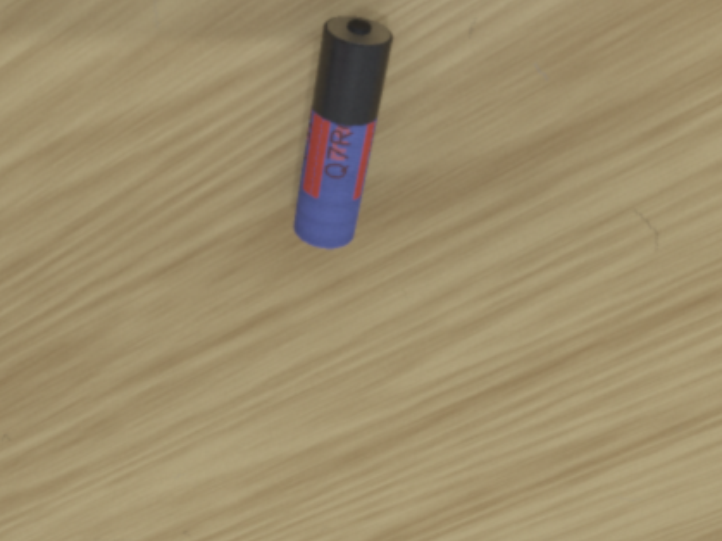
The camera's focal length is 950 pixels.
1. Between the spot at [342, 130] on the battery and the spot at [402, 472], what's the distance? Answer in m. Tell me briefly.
Close to 0.127 m.
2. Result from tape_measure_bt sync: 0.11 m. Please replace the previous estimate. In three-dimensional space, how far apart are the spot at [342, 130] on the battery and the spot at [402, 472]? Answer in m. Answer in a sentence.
I get 0.11 m.
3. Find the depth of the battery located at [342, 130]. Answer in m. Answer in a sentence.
It's 0.17 m away.
